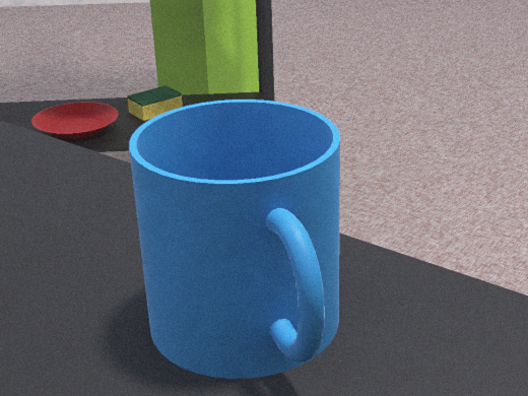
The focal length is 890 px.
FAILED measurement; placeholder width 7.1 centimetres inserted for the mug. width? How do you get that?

Depth: about 38.2 cm
Edges: (140, 239), (338, 239)
Apparent span = 338 - 140 = 198 px
Physical span = depth * apparent span / focal length = 38.2 * 198 / 890 = 8.5 cm
